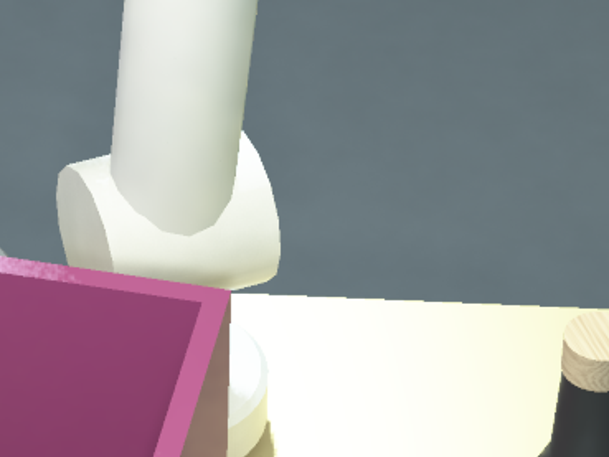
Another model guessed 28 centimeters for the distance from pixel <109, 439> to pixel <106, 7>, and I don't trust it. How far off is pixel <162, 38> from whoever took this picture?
165 centimeters

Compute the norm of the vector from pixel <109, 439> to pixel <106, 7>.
165 centimeters

